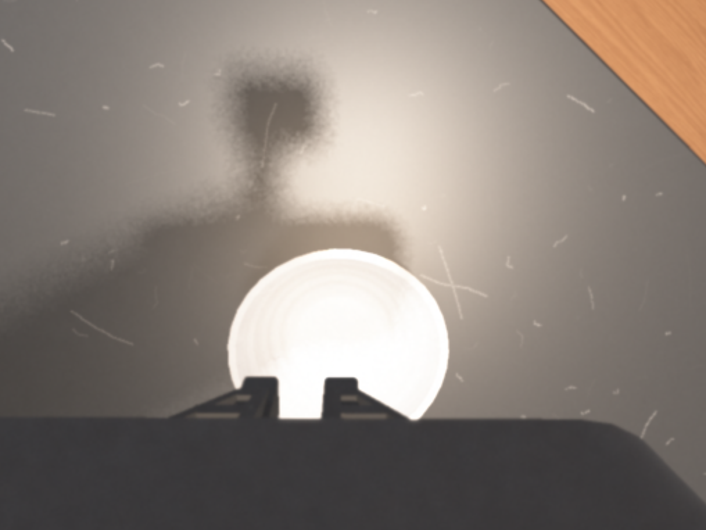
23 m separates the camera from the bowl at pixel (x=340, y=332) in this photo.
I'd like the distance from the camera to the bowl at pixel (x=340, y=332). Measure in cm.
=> That 23 m doesn't fit this picture. I'd estimate 23 centimetres.
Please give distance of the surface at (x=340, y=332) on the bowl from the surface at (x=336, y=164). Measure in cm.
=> 8 centimetres
